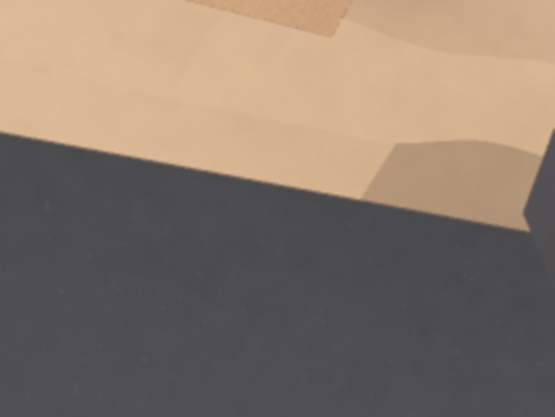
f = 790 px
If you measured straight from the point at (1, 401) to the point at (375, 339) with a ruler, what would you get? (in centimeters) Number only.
103.1

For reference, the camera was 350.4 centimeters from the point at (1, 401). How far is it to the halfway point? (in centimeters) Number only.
175.2

